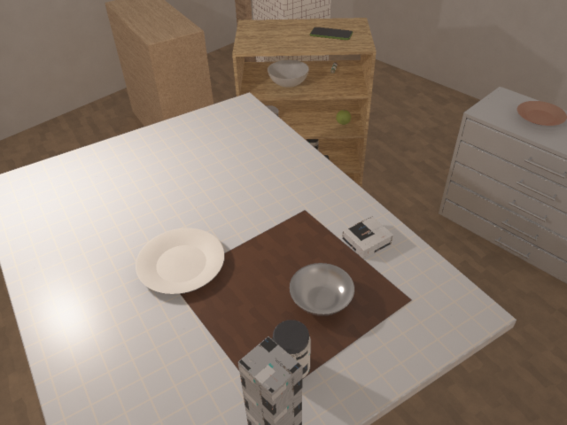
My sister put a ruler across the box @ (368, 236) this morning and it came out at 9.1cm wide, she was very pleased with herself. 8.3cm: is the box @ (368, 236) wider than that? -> yes
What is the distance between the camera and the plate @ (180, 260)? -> 112.3cm
